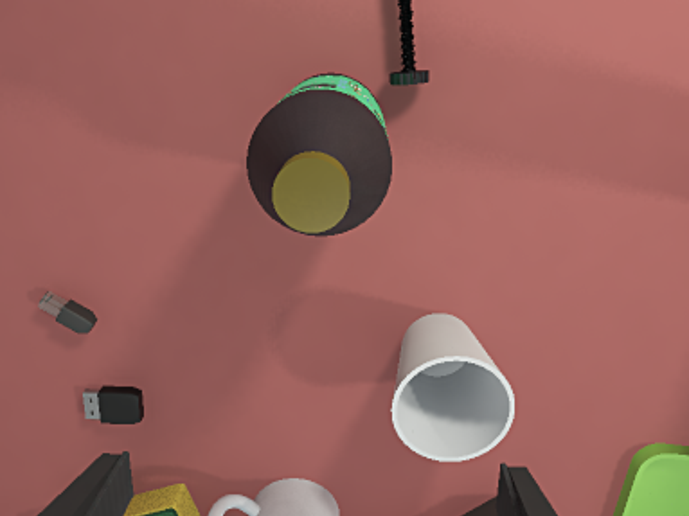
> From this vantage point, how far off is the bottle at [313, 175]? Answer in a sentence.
The distance from the camera to the bottle at [313, 175] is 24 centimeters.
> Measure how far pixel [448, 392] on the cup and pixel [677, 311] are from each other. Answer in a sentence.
The 3D distance between pixel [448, 392] on the cup and pixel [677, 311] comes to 17.4 centimeters.
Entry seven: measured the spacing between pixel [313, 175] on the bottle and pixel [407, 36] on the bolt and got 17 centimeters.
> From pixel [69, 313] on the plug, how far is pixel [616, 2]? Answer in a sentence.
Taking depth into account, pixel [69, 313] on the plug and pixel [616, 2] are 40.6 centimeters apart.
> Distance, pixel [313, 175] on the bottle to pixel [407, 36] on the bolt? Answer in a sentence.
A straight line from pixel [313, 175] on the bottle to pixel [407, 36] on the bolt would be 17 centimeters long.
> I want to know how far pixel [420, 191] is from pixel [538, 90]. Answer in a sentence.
A straight line from pixel [420, 191] to pixel [538, 90] would be 9.7 centimeters long.
